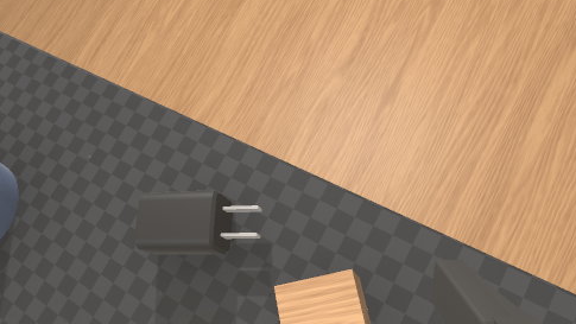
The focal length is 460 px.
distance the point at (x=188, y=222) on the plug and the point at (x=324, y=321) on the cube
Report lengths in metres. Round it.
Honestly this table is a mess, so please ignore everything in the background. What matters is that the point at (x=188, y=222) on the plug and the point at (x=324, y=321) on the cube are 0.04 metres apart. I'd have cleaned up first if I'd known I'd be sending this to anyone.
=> 0.04 metres
